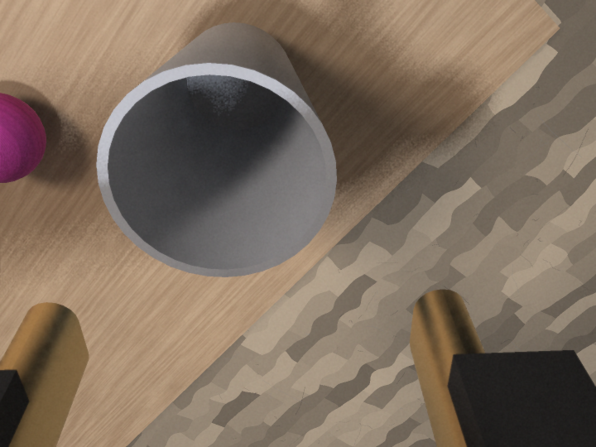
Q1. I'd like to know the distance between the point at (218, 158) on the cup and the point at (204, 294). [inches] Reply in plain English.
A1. Roughly 3.8in in a straight line.

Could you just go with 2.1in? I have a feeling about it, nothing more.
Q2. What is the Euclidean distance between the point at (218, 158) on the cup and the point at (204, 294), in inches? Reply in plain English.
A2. approx 3.8in

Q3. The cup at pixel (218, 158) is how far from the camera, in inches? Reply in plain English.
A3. Approximately 9in.

